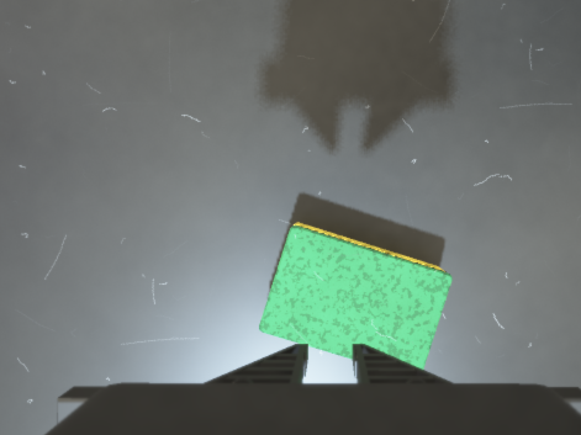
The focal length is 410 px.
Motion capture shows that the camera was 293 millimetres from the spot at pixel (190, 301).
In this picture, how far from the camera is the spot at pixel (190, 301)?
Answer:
293 millimetres
